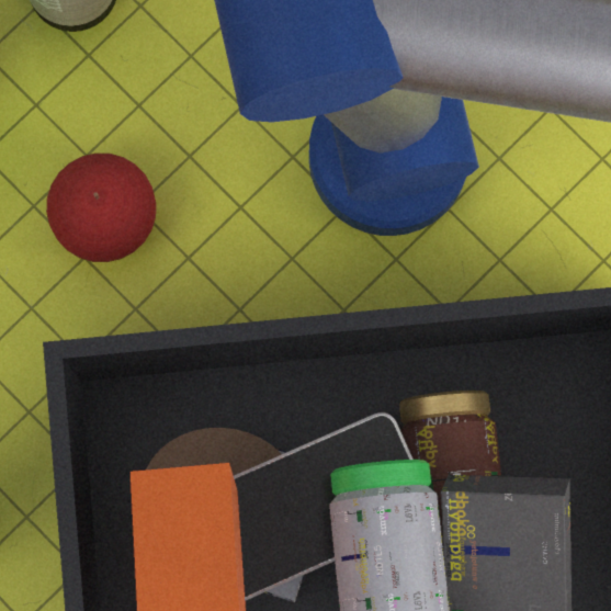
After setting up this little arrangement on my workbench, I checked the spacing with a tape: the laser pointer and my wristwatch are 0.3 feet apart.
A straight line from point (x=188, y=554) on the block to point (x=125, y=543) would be 0.5 feet long.
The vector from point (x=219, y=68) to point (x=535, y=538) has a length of 1.3 feet.
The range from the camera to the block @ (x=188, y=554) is 4.2 feet.
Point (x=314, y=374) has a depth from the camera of 4.7 feet.
